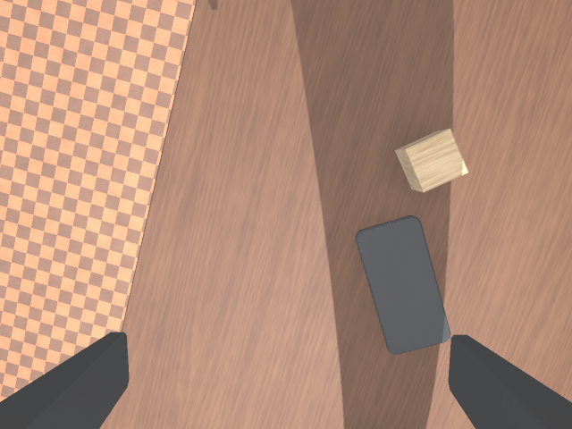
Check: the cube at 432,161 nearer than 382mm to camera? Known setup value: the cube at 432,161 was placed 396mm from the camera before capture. no
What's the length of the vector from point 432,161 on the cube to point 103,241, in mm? 1066
